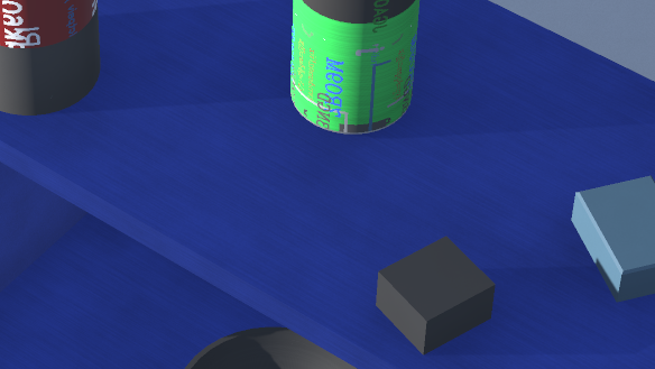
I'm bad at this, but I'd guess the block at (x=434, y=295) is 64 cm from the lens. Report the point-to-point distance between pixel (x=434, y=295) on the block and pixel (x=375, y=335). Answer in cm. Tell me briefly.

Approximately 3.1 centimeters.

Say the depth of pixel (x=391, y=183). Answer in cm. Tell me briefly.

It's 104.5 centimeters away.

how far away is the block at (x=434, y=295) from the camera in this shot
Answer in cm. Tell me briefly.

It's about 97.4 centimeters away.

